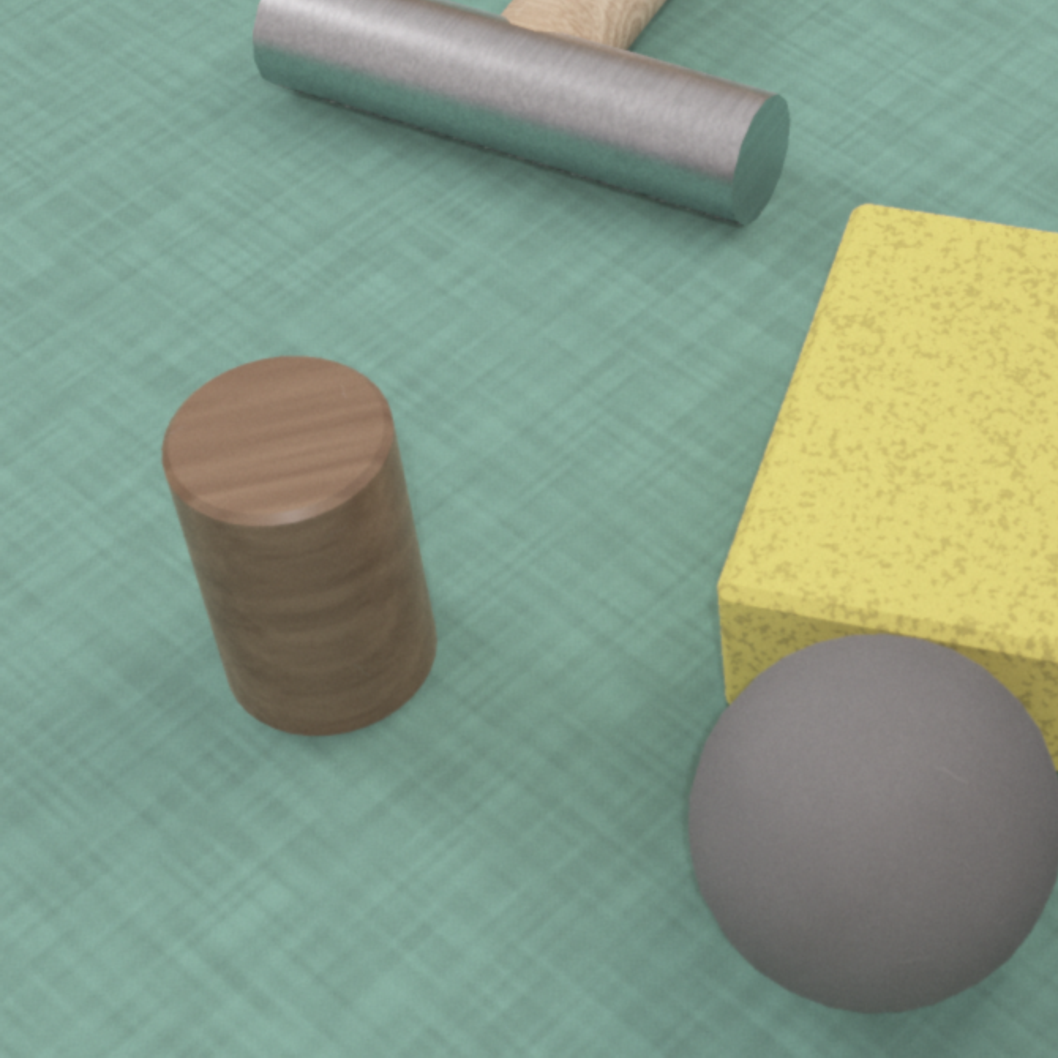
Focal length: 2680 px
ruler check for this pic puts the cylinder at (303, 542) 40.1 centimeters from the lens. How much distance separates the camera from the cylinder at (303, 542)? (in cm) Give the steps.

Depth ≈ 40.1 cm (given)
There's nothing to calculate: the depth is 40.1 cm.
